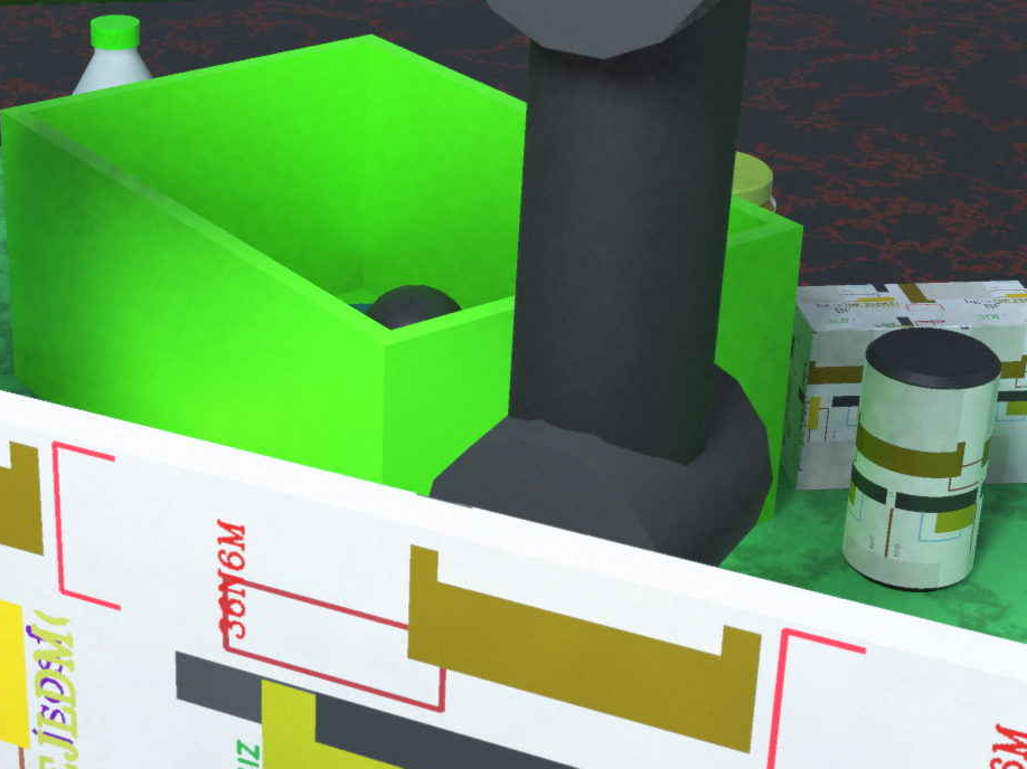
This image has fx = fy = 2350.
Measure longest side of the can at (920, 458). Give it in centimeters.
13.3 cm, roughly.
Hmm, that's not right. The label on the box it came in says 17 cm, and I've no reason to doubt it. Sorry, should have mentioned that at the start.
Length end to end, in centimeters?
It's 17 cm long.
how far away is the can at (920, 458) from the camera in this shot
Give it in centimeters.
147.3 cm from the camera.
